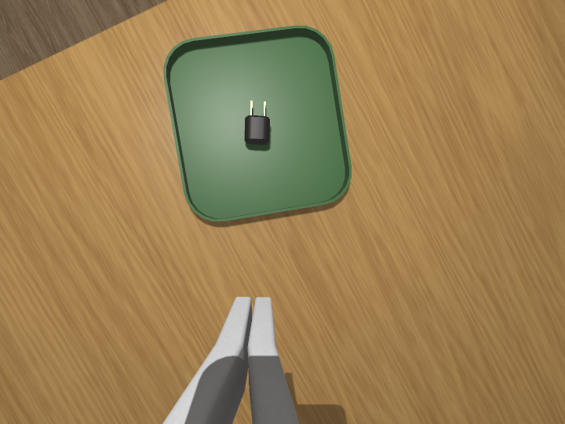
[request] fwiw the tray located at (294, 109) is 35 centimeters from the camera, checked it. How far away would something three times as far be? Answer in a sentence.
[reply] That comes to 105 centimeters.
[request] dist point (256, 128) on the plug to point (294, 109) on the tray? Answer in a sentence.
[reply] I get 5.2 centimeters.
